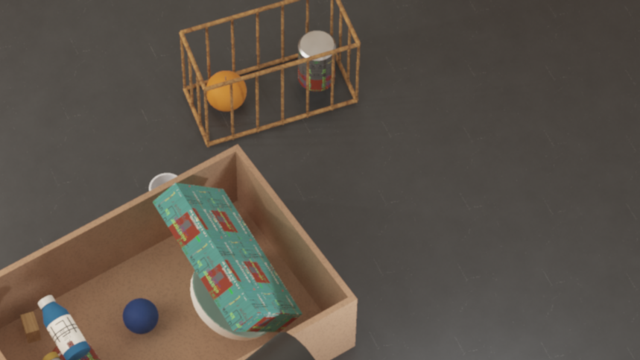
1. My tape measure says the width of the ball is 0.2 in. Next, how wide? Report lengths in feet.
I think there's been a mix-up: it looks like 0.2 ft, not 0.2 in.
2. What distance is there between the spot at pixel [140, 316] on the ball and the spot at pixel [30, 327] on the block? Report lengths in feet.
0.7 ft
